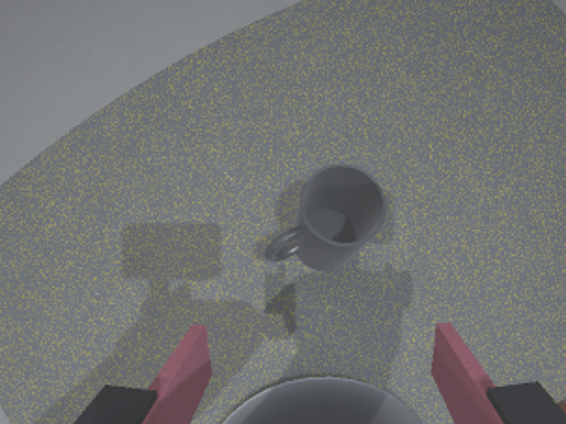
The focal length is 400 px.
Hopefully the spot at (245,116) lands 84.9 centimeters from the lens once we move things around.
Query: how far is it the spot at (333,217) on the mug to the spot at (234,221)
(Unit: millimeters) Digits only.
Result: 107
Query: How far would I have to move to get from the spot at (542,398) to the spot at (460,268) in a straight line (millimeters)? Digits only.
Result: 375
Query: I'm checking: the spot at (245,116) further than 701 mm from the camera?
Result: No
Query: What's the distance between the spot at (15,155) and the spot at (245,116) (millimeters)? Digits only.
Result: 1390
